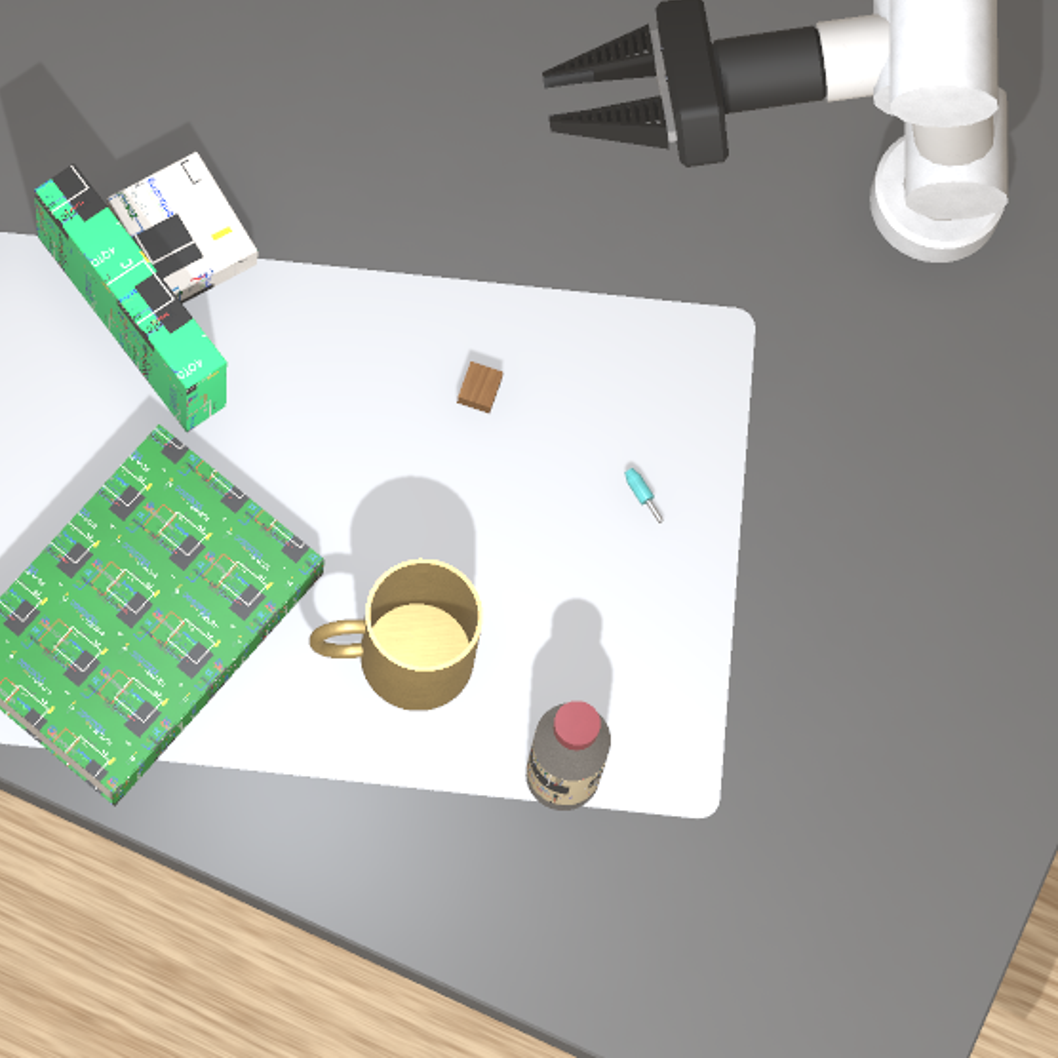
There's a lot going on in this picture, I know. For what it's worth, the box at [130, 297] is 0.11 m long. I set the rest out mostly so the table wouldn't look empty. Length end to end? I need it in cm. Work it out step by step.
Physical size = 11.0 cm (your figure)
There's nothing to calculate: the length is 11.0 cm.
